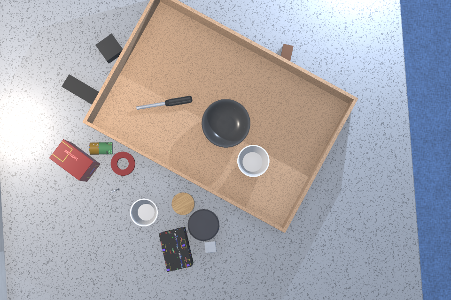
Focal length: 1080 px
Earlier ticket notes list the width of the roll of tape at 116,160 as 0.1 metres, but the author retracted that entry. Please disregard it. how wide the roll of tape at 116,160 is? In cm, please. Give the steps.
Depth ≈ 290.6 cm
Opposite edges: (111, 163), (135, 163)
Size in pixels = 135 - 111 = 24 px
Real size = depth · size in pixels / focal length = 290.6 · 24 / 1080 = 6.5 cm
